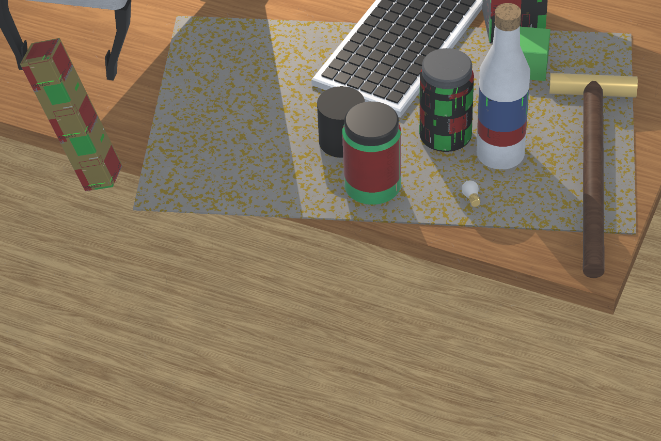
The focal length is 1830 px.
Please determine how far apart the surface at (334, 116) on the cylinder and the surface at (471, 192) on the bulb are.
0.19 metres

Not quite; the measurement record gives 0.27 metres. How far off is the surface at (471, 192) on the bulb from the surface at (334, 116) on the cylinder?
0.27 metres

